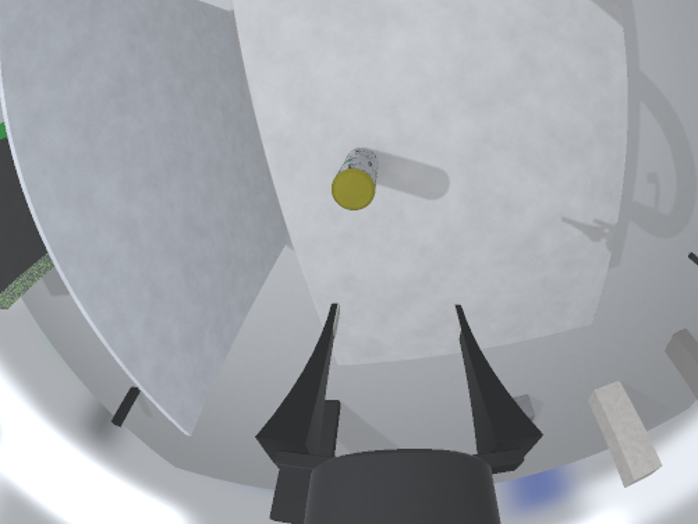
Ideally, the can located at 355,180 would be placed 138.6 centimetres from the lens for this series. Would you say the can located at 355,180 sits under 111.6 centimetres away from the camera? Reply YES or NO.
YES.
